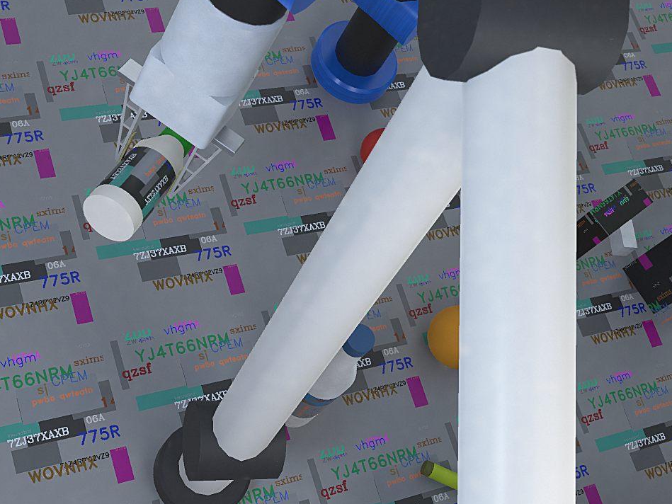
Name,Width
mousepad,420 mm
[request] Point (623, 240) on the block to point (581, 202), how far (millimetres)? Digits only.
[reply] 83
